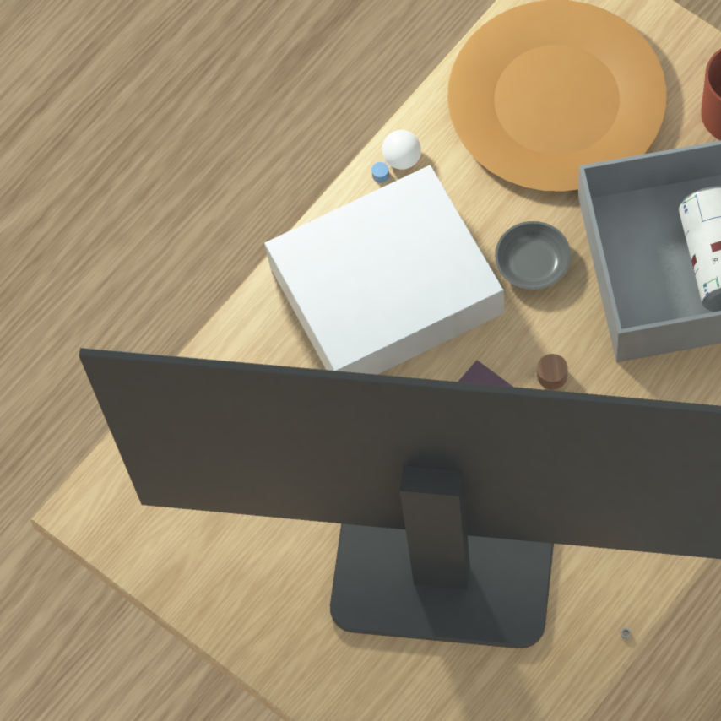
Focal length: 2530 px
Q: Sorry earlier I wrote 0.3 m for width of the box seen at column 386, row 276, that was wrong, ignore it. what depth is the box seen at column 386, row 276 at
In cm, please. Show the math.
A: Actual size ≈ 20.2 cm
Endpoints: (299, 319), (471, 235)
Size in pixels = √((471 − 299)² + (319 − 235)²) = 191 px
Depth = focal length × actual size ÷ size in pixels = 2530 × 20.2 ÷ 191 = 267.6 cm
